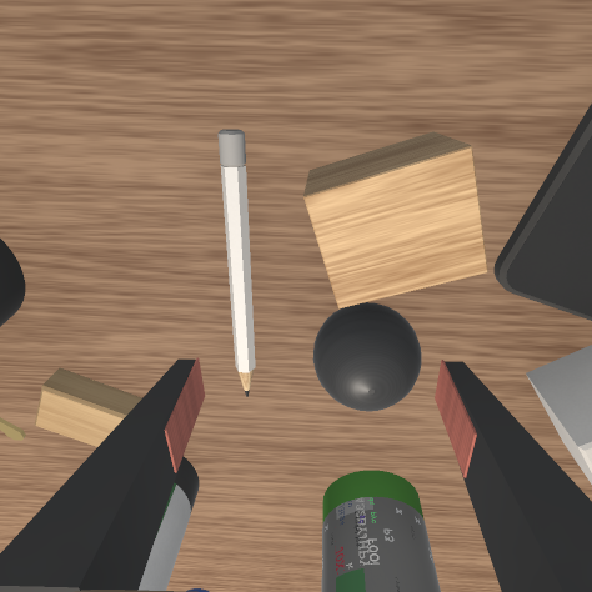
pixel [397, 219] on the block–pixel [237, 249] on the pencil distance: 6 cm
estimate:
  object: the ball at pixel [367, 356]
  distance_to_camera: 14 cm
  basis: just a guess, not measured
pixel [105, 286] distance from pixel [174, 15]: 10 cm
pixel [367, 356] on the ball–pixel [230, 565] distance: 20 cm
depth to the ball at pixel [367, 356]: 13 cm
